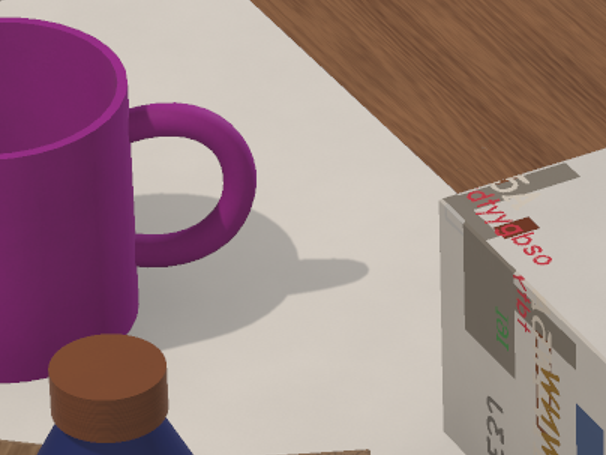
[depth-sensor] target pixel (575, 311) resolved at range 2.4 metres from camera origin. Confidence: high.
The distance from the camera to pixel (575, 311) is 2.4 metres.
